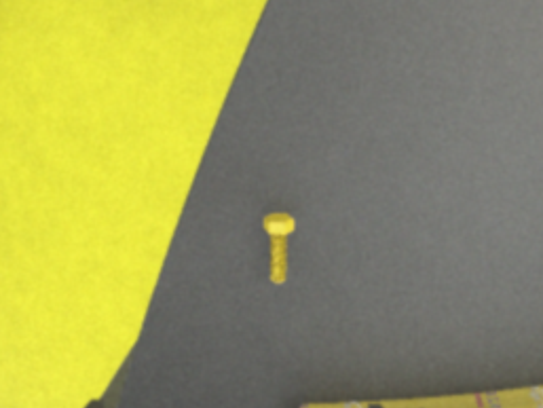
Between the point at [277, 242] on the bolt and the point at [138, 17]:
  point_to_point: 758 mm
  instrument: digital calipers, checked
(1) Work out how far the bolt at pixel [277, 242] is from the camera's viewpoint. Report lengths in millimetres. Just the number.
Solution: 227
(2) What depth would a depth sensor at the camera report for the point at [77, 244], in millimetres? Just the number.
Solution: 1033
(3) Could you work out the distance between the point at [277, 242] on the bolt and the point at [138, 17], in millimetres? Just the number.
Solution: 758
